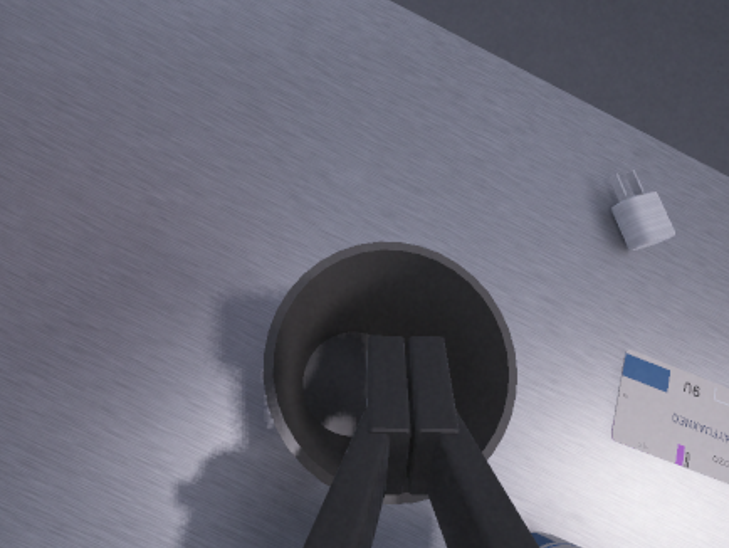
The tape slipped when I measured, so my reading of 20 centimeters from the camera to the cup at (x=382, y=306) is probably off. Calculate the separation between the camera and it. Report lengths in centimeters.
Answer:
Close to 21 centimeters.
